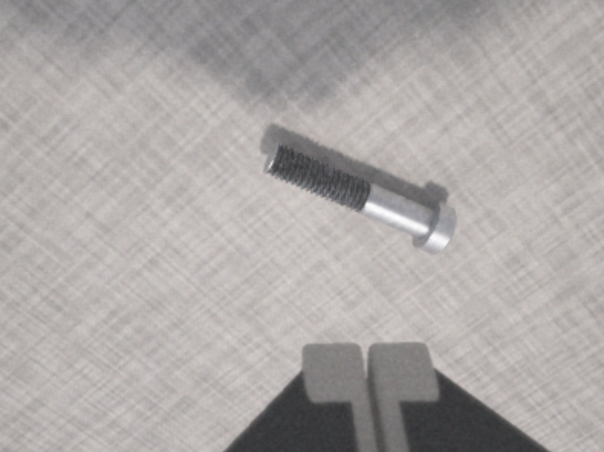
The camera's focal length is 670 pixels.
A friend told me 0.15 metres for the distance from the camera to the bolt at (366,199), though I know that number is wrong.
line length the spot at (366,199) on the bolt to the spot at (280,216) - 0.023 metres.
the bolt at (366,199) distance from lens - 0.154 metres.
